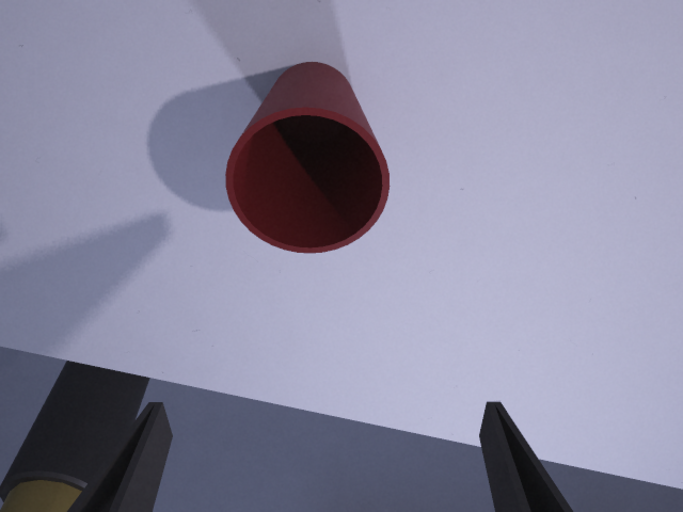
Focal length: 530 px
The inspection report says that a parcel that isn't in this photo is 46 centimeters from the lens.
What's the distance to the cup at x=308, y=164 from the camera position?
28 centimeters.
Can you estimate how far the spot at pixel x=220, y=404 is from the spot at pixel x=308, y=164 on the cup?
174.4 centimeters.
